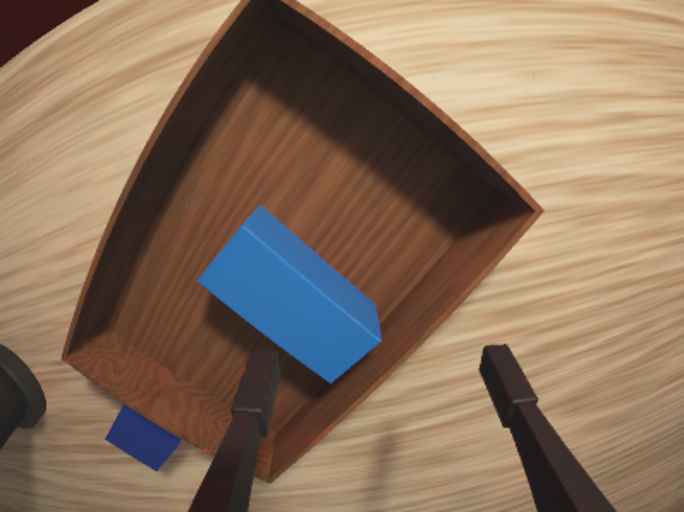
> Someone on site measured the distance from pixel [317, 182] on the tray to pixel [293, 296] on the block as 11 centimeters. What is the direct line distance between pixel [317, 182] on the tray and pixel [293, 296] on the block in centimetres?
11 centimeters.
